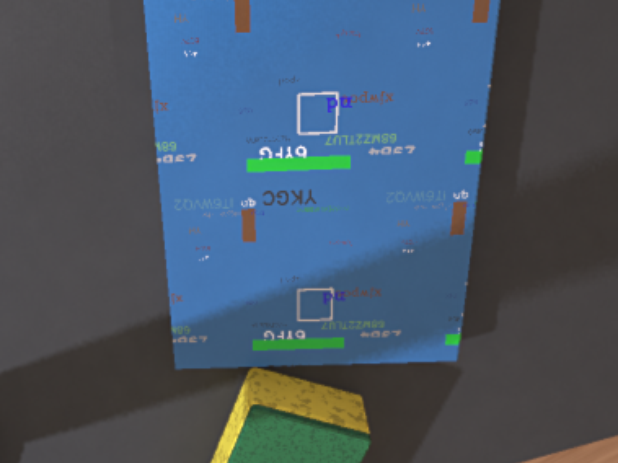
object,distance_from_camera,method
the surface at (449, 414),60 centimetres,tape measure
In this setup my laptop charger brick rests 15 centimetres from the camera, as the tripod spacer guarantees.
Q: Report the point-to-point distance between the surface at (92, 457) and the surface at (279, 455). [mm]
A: About 148 millimeters
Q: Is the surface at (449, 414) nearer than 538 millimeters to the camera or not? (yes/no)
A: No
